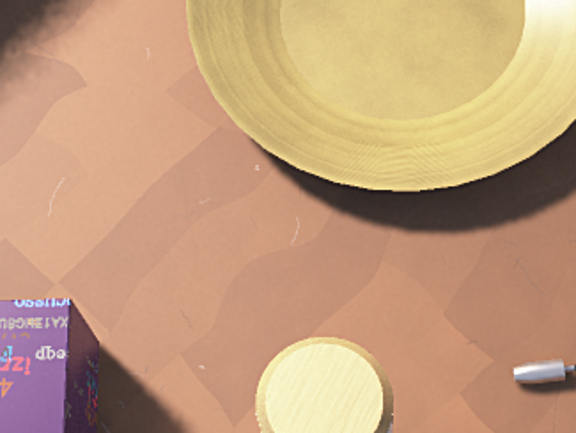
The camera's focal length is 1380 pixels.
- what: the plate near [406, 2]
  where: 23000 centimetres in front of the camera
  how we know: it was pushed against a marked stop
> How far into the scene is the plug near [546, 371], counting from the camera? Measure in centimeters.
approximately 65.2 centimetres
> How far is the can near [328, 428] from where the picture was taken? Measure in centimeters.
approximately 52.2 centimetres
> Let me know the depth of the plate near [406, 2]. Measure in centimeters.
About 73.6 centimetres, going by the photo. Is 23000 centimetres a typo?
